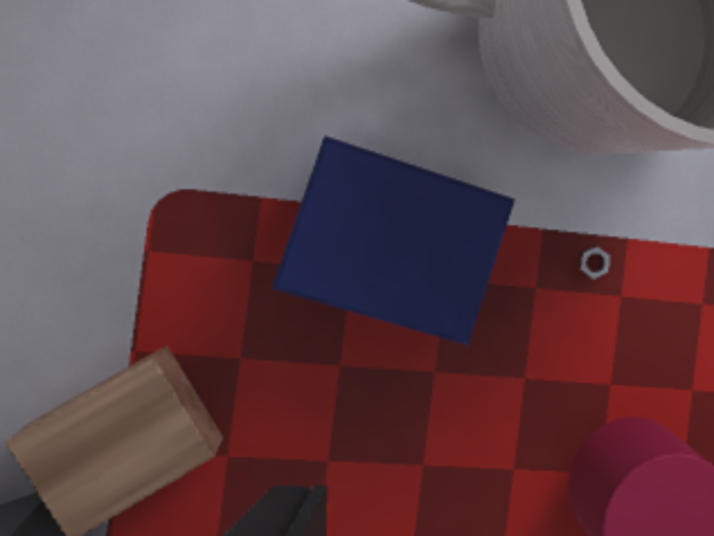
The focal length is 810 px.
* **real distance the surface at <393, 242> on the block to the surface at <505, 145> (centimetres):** 6.7
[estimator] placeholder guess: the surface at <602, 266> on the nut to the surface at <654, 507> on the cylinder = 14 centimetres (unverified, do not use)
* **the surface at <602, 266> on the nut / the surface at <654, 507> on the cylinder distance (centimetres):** 7.8
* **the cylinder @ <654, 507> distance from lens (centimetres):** 24.1
